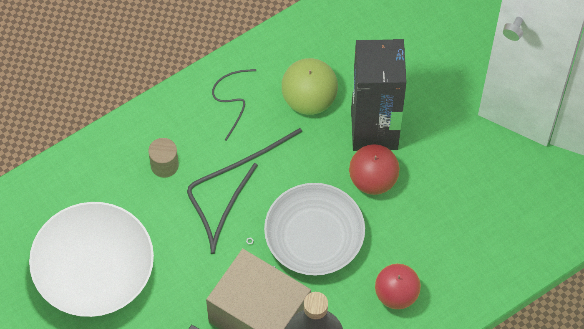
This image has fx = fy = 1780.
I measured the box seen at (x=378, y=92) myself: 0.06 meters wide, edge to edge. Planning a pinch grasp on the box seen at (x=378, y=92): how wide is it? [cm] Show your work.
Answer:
True size ≈ 6.0 cm (as stated)
There's nothing to calculate: the width is 6.0 cm.
